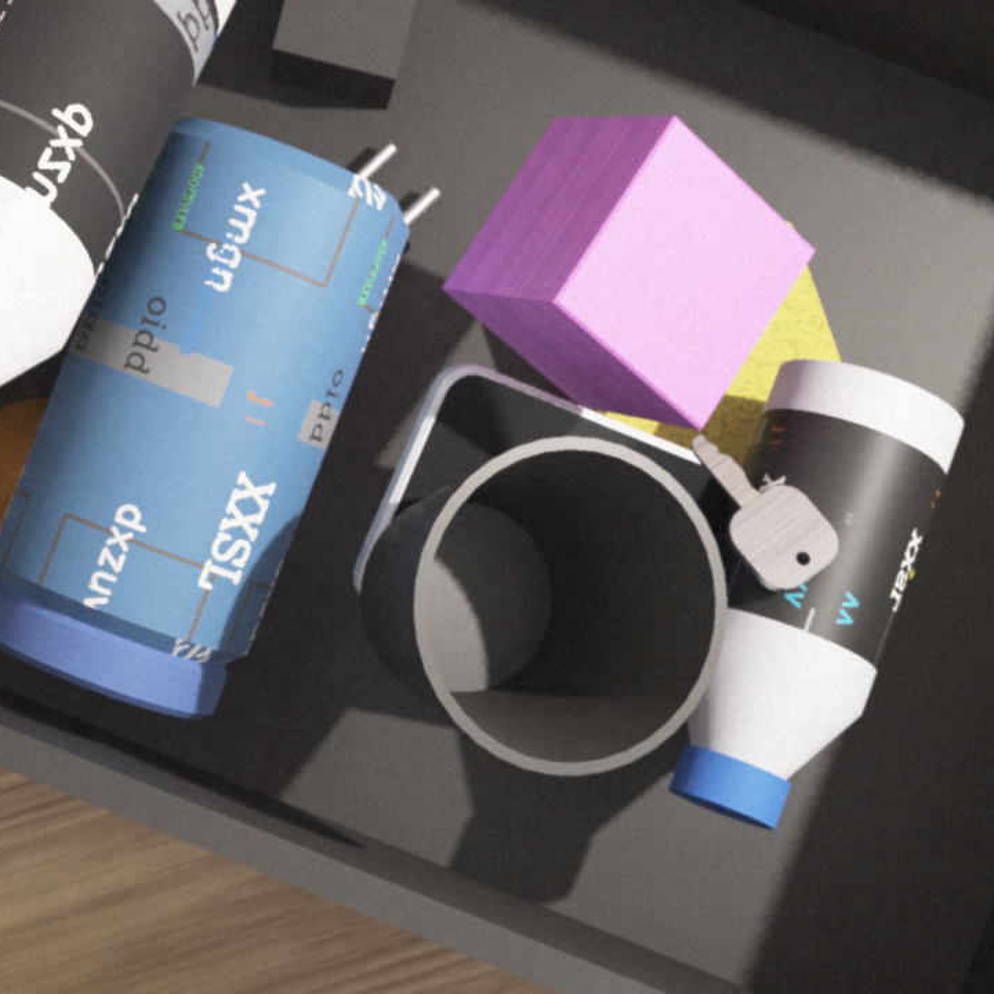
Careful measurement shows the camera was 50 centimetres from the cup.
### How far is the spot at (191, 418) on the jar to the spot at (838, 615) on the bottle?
Roughly 14.6 centimetres

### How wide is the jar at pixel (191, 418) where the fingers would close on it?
Roughly 5.7 centimetres

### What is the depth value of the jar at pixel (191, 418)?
Roughly 45.6 centimetres

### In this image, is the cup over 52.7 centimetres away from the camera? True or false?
False

